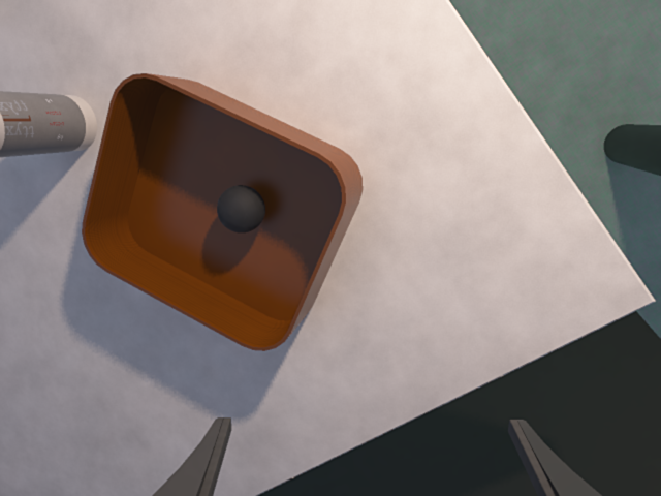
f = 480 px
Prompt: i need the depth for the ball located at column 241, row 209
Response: 0.407m

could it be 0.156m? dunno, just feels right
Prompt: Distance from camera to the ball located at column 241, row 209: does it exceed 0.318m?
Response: Yes

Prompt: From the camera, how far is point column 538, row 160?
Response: 0.376m

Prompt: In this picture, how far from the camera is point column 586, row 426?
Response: 0.673m

